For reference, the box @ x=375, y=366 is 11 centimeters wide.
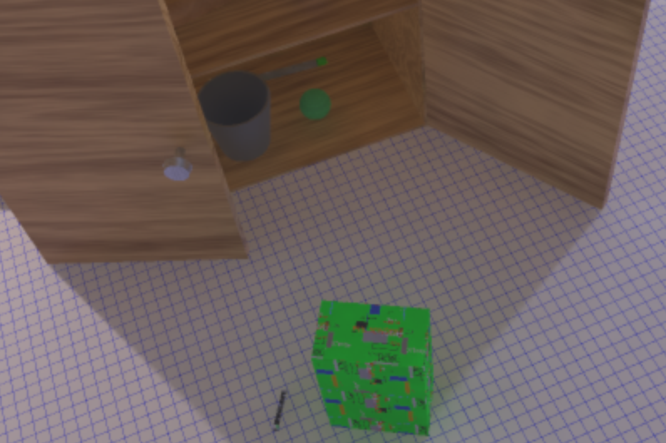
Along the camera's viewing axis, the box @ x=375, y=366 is 84 centimeters out.
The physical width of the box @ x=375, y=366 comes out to 11 centimeters.
